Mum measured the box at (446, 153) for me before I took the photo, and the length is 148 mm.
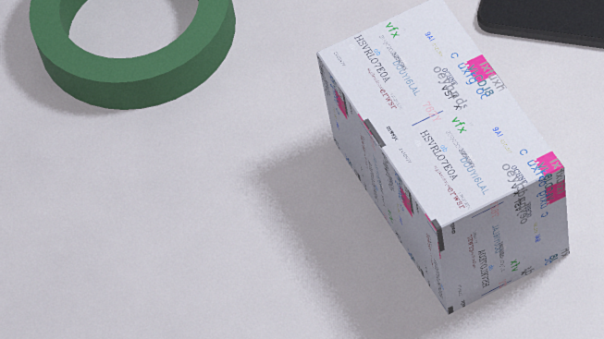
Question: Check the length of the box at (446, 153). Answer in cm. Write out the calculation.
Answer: Real span ≈ 14.8 cm (given)
So the length is 14.8 cm.
